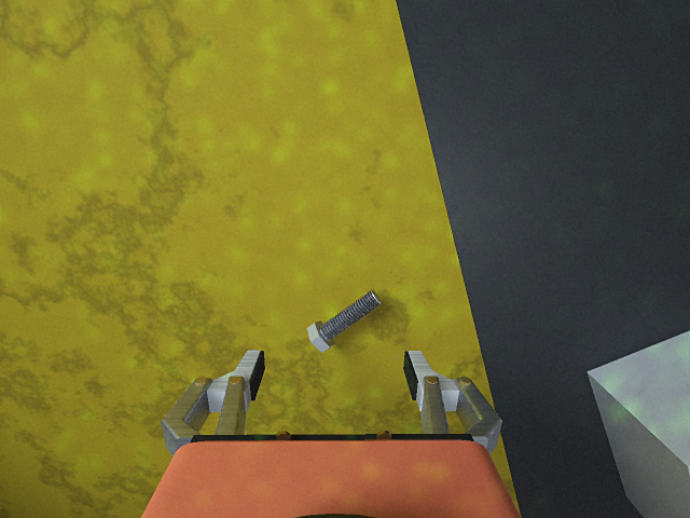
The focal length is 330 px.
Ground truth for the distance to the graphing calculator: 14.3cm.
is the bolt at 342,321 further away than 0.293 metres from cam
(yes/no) no
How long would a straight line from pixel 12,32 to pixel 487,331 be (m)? 0.321 metres
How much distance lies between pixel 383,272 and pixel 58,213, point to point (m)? 0.2 metres
